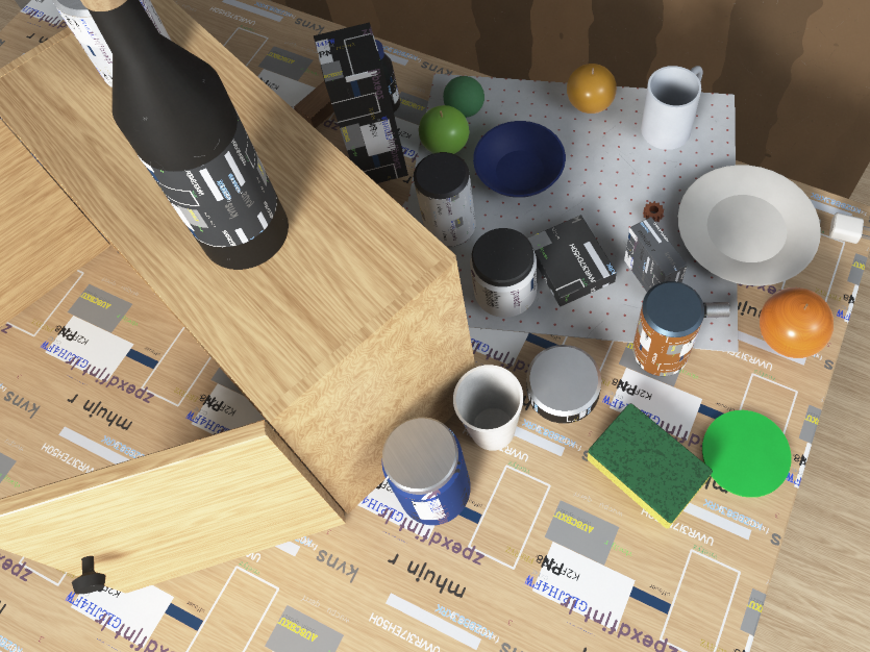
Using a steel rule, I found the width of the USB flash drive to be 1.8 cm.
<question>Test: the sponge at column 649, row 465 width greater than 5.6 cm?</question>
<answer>yep</answer>
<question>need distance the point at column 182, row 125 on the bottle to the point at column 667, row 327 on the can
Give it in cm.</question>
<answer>53.6 cm</answer>
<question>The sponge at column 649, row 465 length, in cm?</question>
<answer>11.4 cm</answer>
